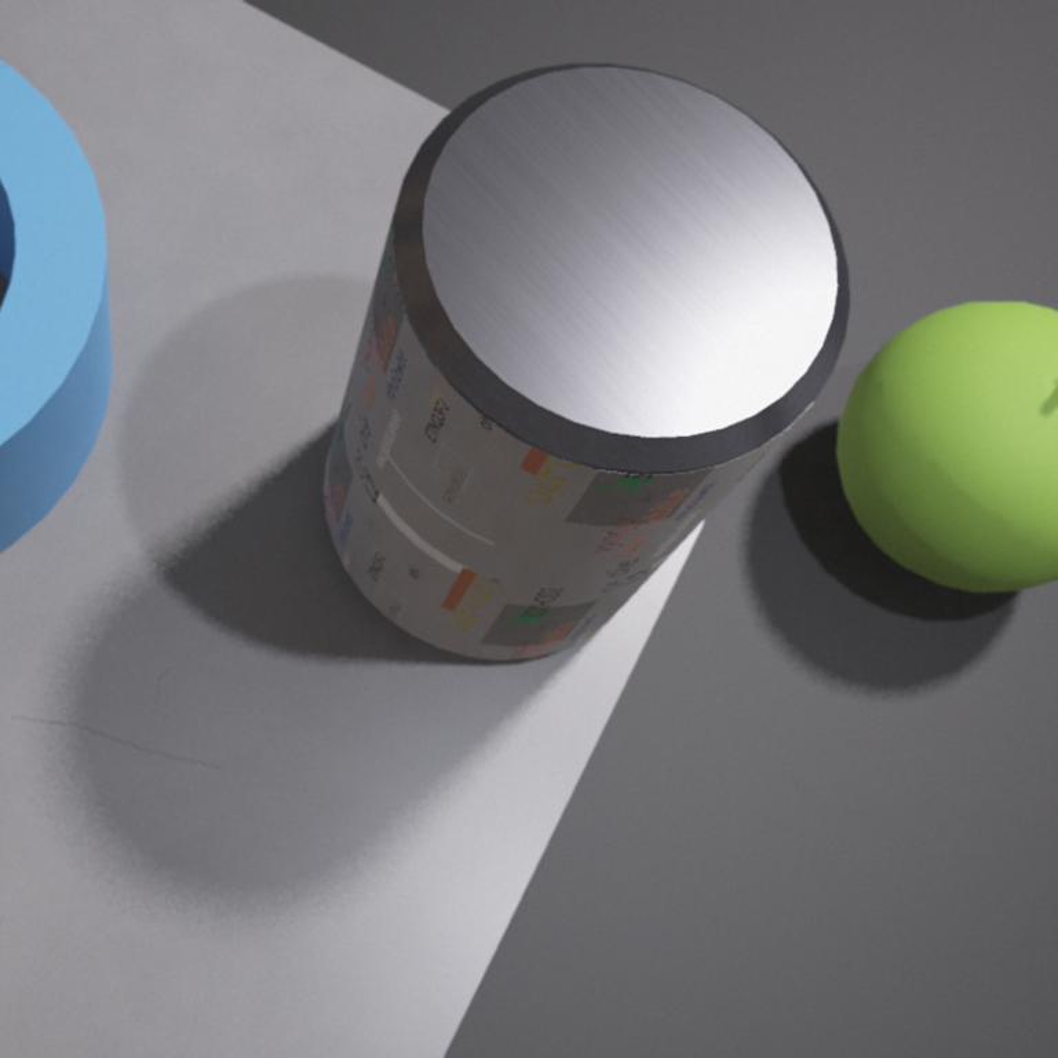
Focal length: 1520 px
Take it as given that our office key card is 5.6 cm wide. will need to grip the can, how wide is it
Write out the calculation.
Distance from the camera ~ 24.2 cm
Opposite edges: (396, 205), (717, 505)
Apparent size = sqrt((717 - 396)**2 + (505 - 205)**2) = 439 px
Physical size = distance from the camera * apparent size / focal length = 24.2 * 439 / 1520 = 7.0 cm
